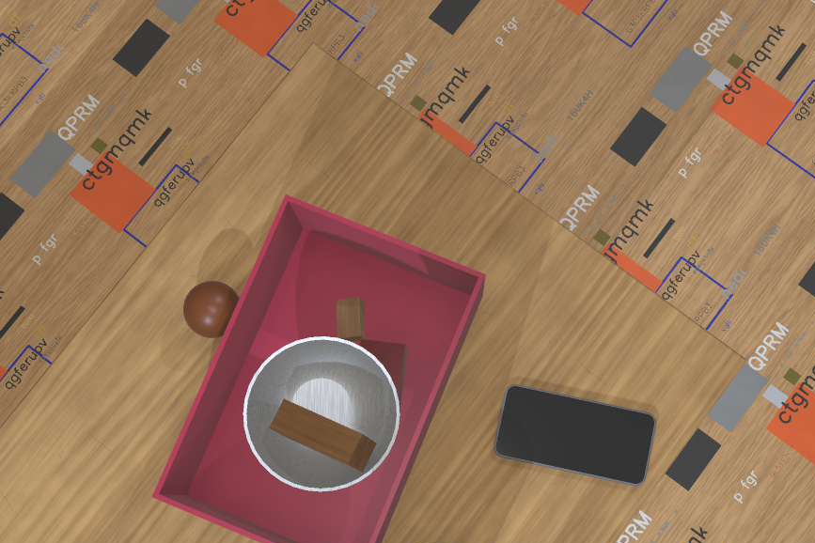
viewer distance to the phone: 1.3 m
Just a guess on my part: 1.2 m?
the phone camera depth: 1.3 m
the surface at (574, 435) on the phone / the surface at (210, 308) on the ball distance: 0.4 m
